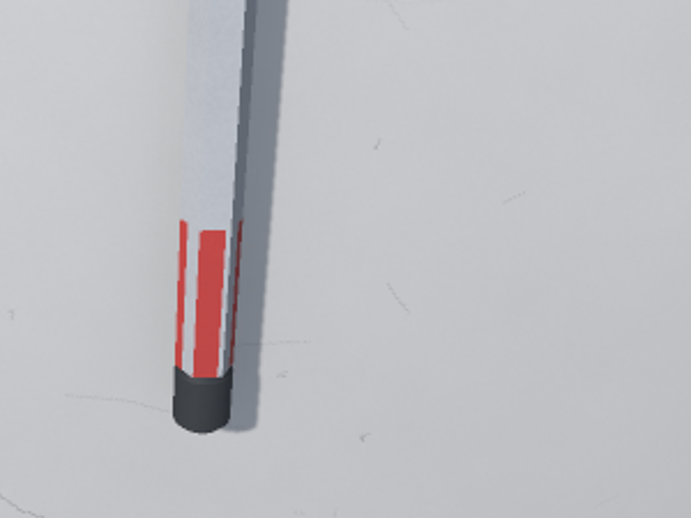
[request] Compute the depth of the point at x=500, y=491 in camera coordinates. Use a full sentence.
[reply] The point at x=500, y=491 is at a depth of 260 mm.
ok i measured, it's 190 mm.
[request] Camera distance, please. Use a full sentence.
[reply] The z-distance from the camera to the point at x=500, y=491 is 190 mm.
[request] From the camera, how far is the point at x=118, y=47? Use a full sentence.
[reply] The camera is separated from the point at x=118, y=47 by 148 mm.
